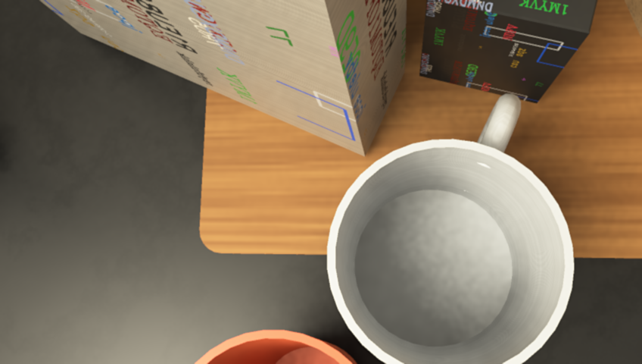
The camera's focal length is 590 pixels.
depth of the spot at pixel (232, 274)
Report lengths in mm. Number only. 332
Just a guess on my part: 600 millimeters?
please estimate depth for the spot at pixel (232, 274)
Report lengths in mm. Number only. 332
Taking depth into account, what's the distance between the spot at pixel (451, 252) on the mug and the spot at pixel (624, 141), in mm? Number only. 110
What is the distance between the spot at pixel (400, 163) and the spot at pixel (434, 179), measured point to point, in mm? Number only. 58
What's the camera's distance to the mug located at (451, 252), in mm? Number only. 314
